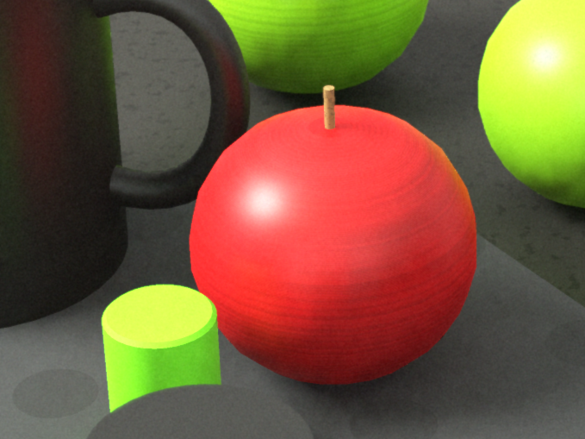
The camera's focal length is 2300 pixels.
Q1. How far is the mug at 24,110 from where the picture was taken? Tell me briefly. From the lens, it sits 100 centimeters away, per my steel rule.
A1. 100 centimeters.

